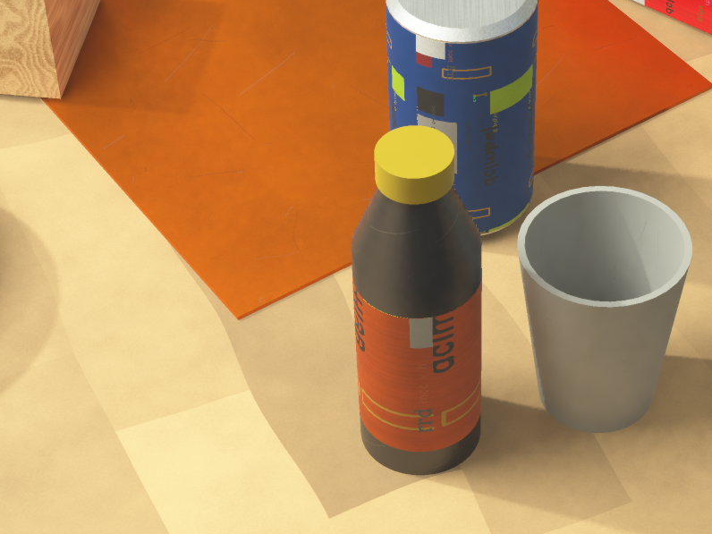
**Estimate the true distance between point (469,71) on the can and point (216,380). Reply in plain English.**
Around 0.173 m, point to point.

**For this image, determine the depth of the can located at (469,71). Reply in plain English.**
Its depth is about 0.939 m.

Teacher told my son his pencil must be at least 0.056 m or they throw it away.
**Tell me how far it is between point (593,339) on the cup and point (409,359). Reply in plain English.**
That's roughly 0.075 m.

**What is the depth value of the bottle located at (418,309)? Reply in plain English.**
The depth is 0.846 m.

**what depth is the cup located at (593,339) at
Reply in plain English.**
It's 0.878 m away.

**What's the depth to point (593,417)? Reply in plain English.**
It's about 0.92 m away.

